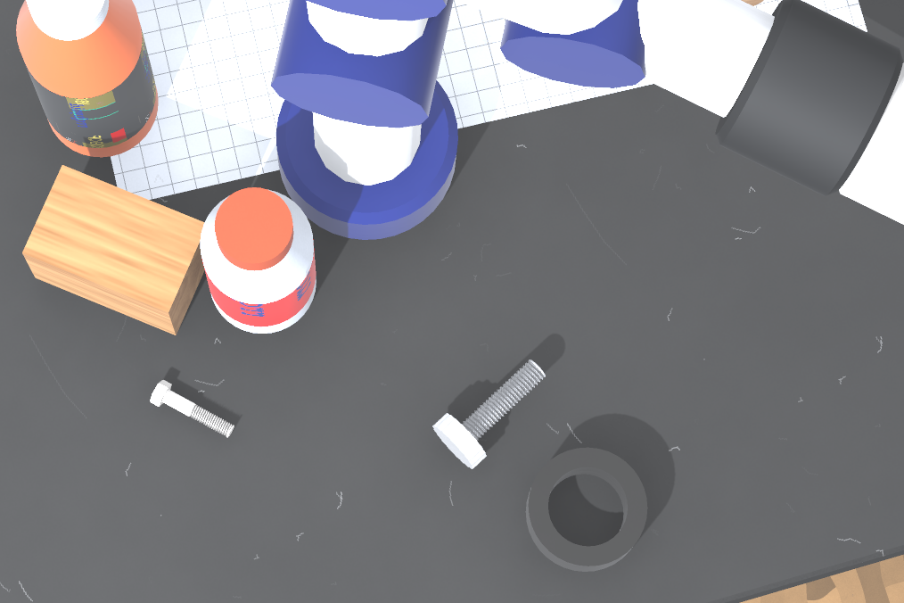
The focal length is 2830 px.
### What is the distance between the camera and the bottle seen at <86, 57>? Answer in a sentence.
Relative to the camera, the bottle seen at <86, 57> sits at a depth of 1080 millimetres.

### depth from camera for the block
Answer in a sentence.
The camera is separated from the block by 1138 millimetres.

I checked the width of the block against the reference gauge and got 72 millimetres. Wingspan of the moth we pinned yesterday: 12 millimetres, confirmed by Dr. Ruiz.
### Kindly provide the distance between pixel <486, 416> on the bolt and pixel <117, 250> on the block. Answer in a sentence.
The straight-line distance between pixel <486, 416> on the bolt and pixel <117, 250> on the block is 164 millimetres.

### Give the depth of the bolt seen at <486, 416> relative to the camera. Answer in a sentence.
Seen from the camera, the bolt seen at <486, 416> lies at a depth of 1154 millimetres.

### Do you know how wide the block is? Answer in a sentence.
The width of the block is 72 millimetres.

